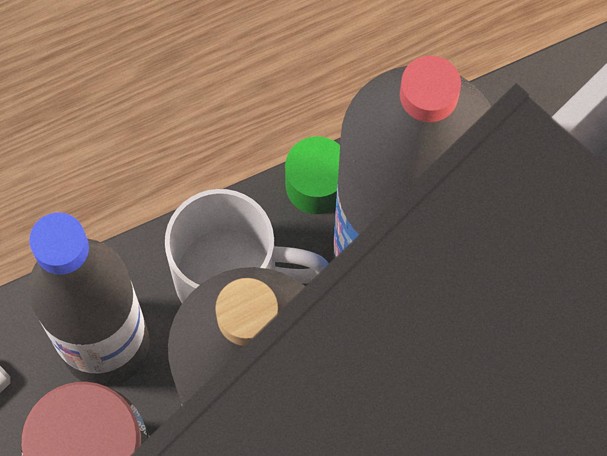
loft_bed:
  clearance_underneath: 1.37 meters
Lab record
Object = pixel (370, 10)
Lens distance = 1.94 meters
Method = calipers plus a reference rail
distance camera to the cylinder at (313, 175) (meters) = 0.98
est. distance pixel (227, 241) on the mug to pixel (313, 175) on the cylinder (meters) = 0.07
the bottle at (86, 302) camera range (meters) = 0.84
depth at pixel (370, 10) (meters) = 1.94
